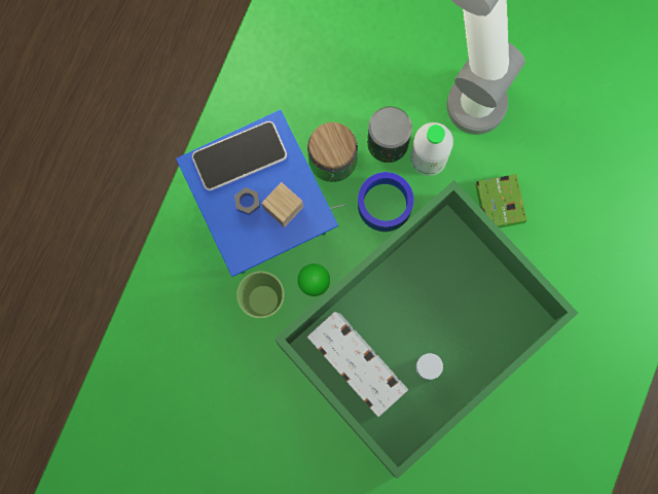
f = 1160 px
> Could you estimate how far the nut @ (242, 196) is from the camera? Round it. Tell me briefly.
Close to 1.9 meters.
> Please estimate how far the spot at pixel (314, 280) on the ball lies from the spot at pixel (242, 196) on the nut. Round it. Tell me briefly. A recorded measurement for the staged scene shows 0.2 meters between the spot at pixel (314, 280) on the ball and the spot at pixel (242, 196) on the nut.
It comes to 0.2 meters.
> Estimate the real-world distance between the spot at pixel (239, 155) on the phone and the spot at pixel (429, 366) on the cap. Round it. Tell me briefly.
Straight line: 0.5 meters.
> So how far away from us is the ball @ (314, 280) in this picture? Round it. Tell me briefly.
2.1 meters.
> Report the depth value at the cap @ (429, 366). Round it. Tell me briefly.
2.1 meters.
